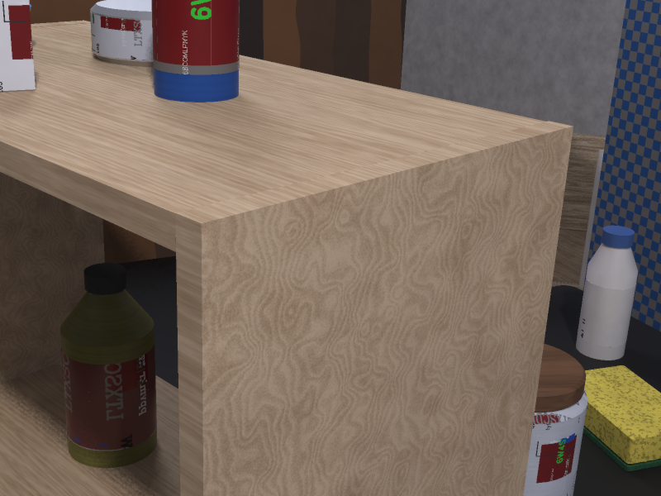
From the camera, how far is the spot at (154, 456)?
It's about 72 centimetres away.
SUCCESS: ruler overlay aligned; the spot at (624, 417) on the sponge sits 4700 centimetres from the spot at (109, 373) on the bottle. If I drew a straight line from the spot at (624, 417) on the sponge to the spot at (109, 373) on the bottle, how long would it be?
That 4700 centimetres doesn't fit this picture. I'd estimate 41.6 centimetres.
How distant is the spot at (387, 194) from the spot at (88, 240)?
51 centimetres
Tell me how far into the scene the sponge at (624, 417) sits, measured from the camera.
Around 76.9 centimetres.
